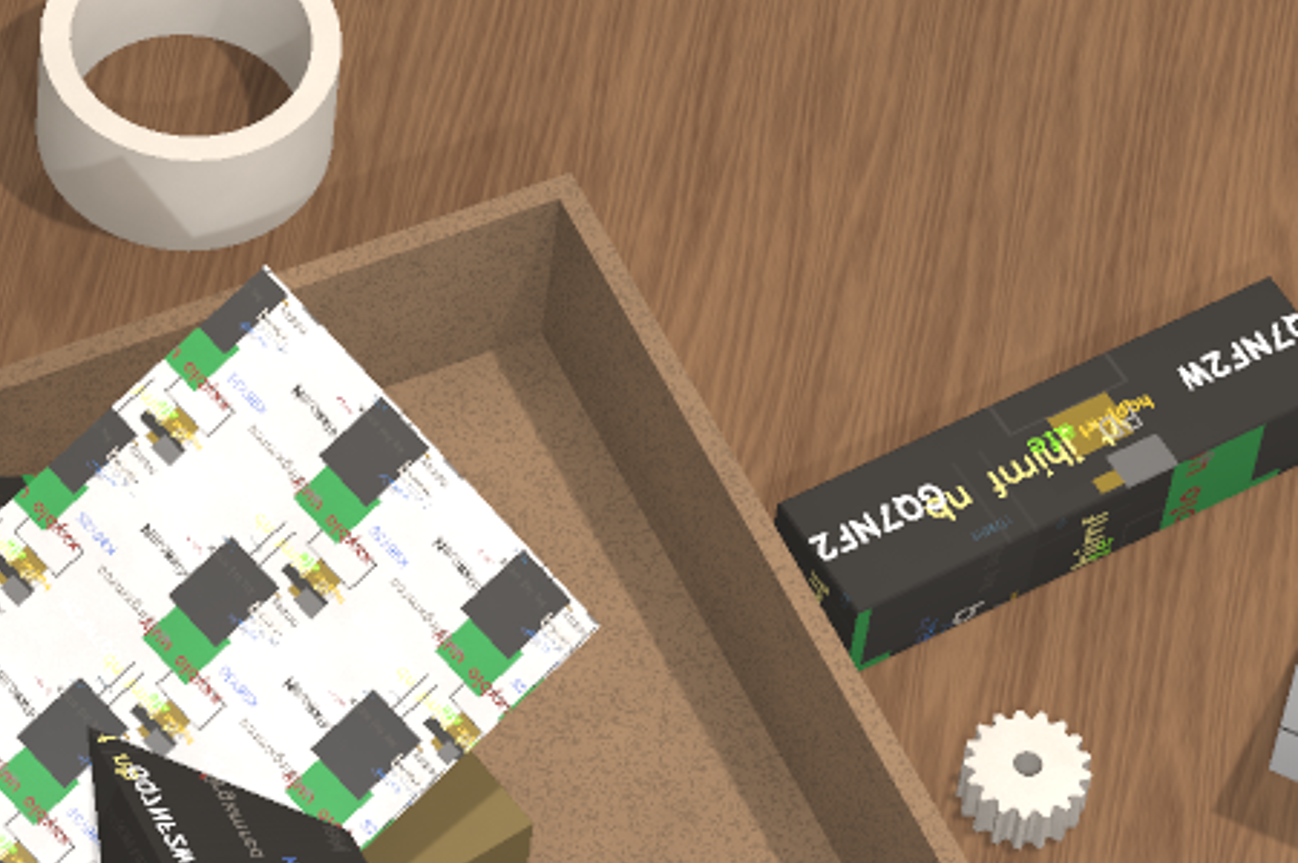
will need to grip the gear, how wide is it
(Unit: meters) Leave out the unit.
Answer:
0.04
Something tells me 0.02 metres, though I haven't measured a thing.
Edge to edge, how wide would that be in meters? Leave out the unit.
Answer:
0.04
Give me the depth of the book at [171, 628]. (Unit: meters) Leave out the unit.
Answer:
2.57
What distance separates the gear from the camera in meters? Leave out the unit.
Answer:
2.69
